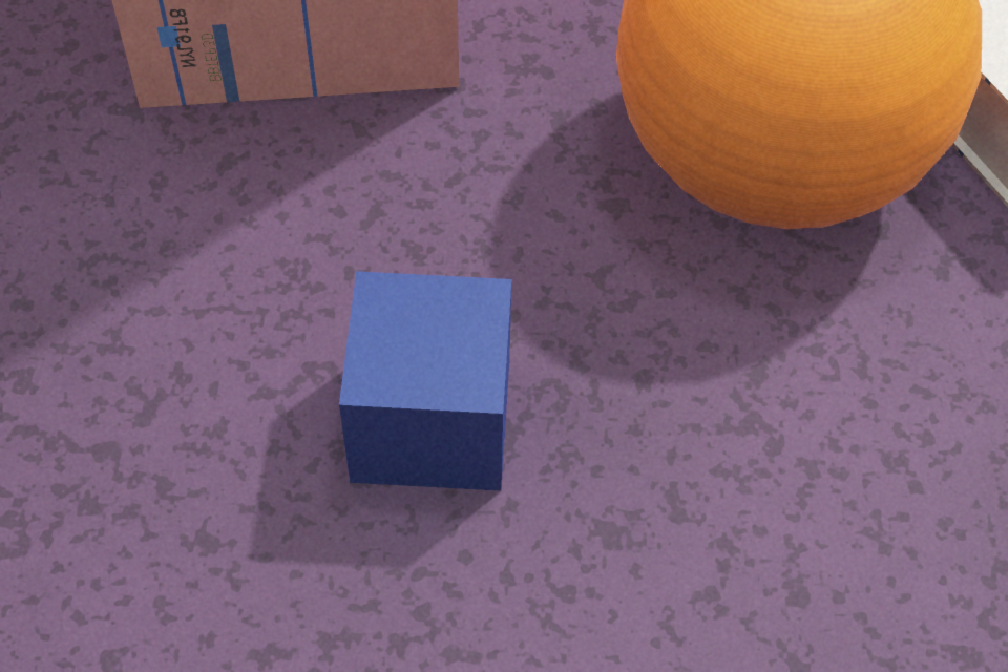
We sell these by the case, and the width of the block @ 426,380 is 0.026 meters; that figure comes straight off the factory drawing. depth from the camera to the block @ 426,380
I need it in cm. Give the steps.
Actual size = 2.6 cm (given)
Edges: (343, 376), (507, 385)
Size in the image = √((507 - 343)² + (385 - 376)²) = 164 px
Focal length ≈ 1650 px
Distance = focal length × actual size / size in the image = 1650 × 2.6 / 164 = 26.2 cm
